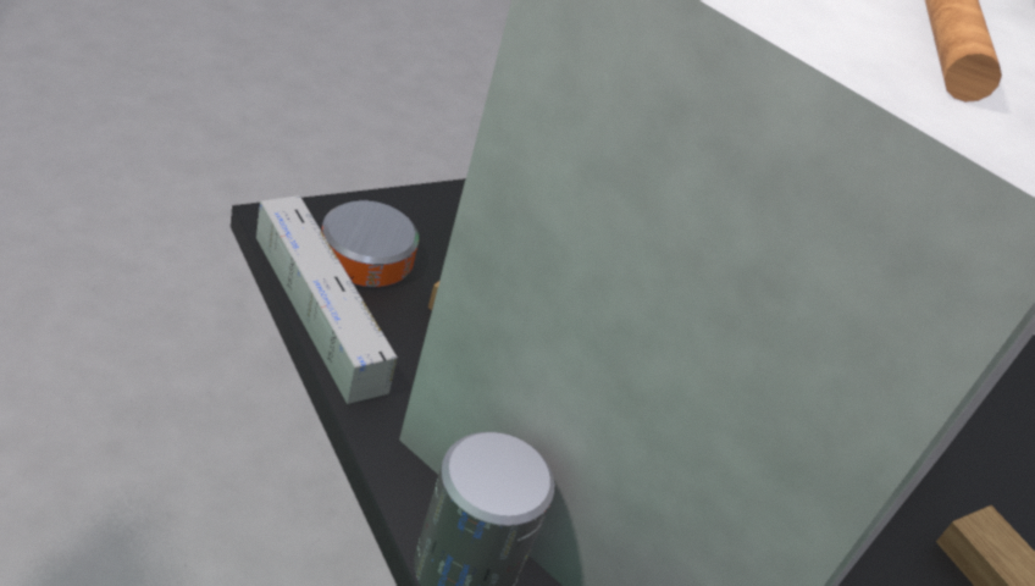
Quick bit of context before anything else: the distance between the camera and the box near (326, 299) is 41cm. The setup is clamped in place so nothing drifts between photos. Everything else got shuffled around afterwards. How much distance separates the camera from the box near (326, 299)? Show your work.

Depth ≈ 41.0 cm (from the question)
So the depth is 41.0 cm.
